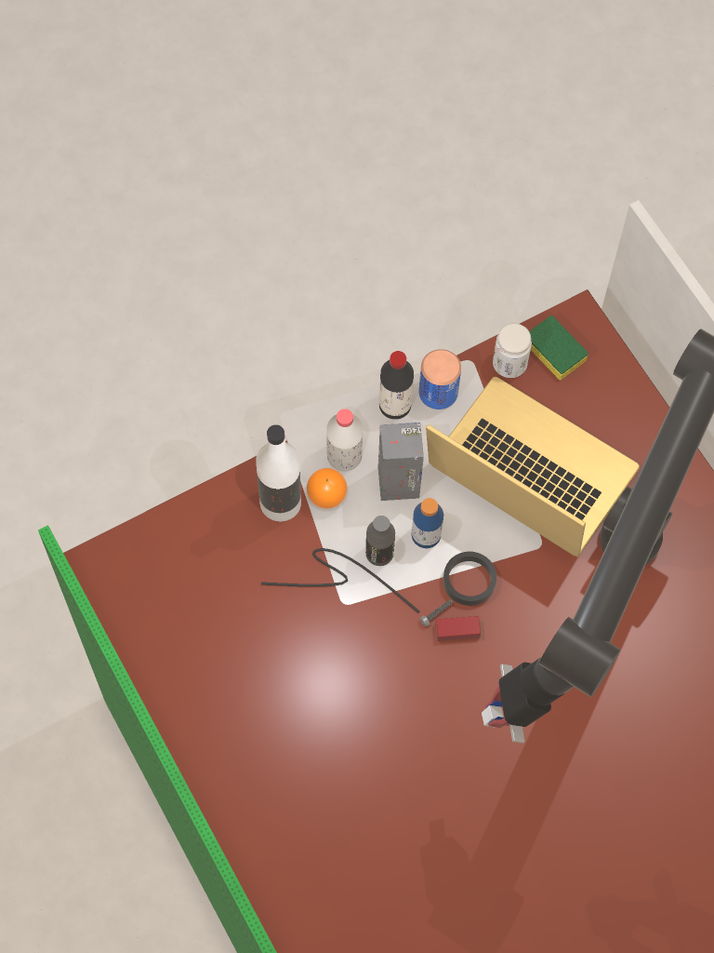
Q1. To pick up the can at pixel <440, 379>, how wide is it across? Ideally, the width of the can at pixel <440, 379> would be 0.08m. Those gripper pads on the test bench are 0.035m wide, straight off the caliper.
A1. ~0.07m.

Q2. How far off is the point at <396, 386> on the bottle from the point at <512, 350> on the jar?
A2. ~0.23m.

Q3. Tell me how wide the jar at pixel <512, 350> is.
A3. ~0.07m.

